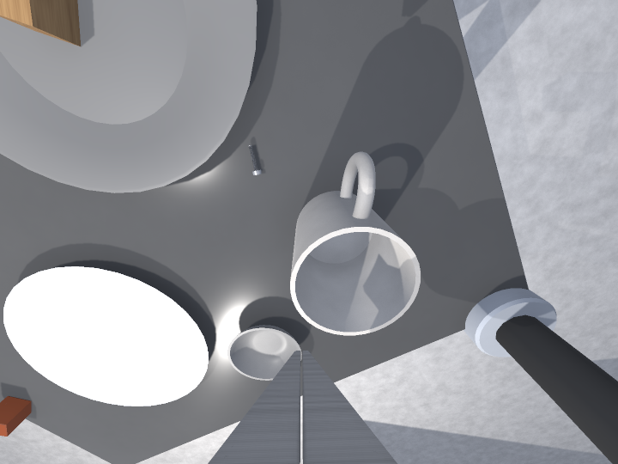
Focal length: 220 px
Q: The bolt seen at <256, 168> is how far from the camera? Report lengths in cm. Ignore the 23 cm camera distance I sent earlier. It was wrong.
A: 19 cm
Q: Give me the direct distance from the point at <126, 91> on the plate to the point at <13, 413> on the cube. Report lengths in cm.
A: 46 cm
